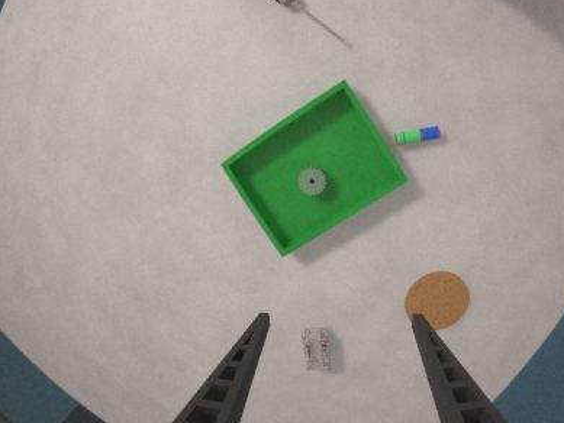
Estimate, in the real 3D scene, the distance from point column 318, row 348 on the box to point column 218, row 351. 161 mm
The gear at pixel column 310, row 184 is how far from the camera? 372 mm
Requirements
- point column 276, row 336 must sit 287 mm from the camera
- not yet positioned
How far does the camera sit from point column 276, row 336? 451 mm
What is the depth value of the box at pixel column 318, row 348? 416 mm
